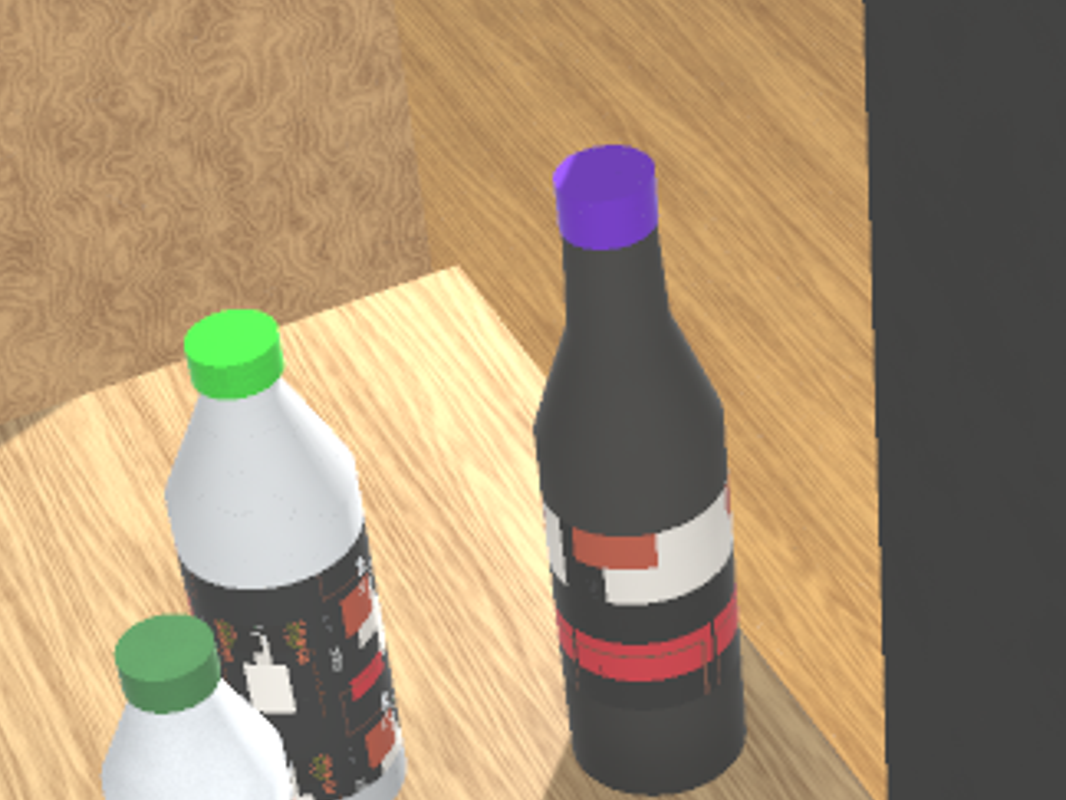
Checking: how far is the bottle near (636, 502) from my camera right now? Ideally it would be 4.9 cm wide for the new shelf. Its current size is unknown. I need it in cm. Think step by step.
True size ≈ 5.7 cm
Endpoints: (542, 480), (725, 460)
Apparent size = √((725 − 542)² + (480 − 460)²) = 184 px
Focal length ≈ 3110 px
Depth = focal length × true size ÷ apparent size = 3110 × 5.7 ÷ 184 = 96.3 cm
